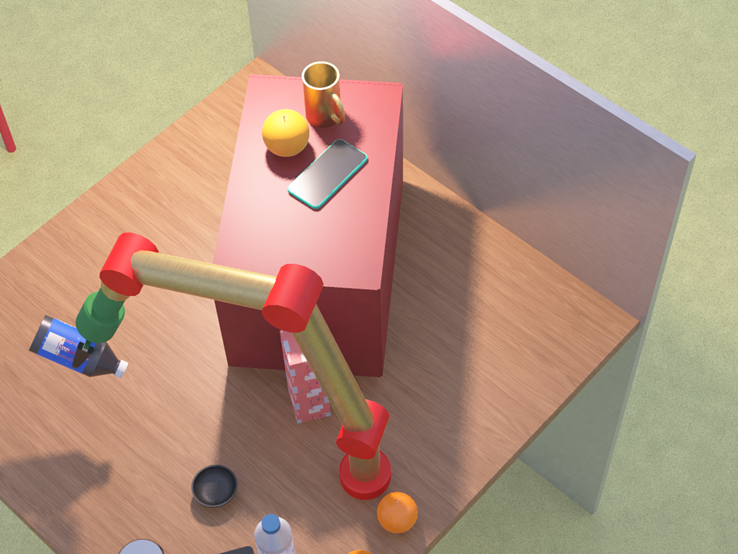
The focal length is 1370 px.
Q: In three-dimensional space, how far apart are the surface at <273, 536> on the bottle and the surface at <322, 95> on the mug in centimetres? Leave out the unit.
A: 77
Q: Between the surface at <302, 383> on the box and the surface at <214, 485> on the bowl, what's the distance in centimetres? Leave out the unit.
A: 25
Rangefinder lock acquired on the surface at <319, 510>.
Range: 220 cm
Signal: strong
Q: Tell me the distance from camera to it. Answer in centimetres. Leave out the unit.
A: 220
